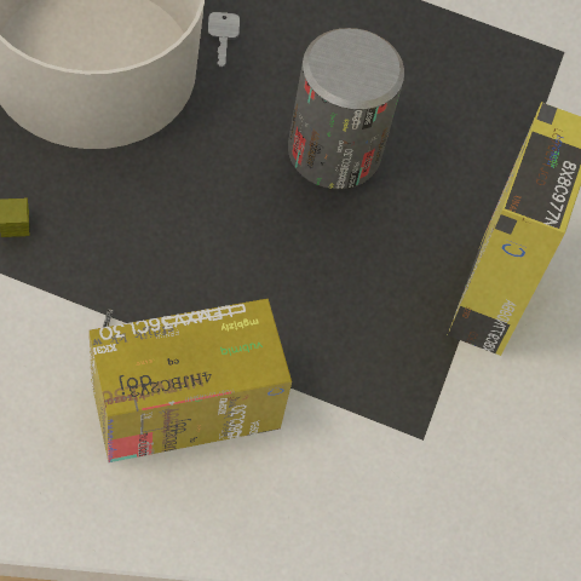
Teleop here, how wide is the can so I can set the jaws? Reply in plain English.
roughly 7 cm
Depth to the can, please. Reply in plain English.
It's roughly 98.1 cm from the lens.
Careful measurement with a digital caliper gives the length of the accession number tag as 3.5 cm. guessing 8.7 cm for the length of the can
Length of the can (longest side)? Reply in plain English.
around 12.4 cm
